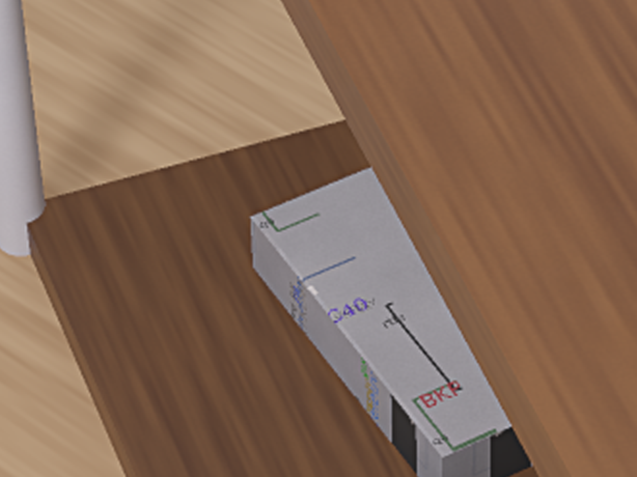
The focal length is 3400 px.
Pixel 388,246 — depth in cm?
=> 93
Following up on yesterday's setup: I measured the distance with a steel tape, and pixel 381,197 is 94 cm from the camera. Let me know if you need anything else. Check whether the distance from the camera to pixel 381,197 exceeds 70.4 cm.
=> Yes
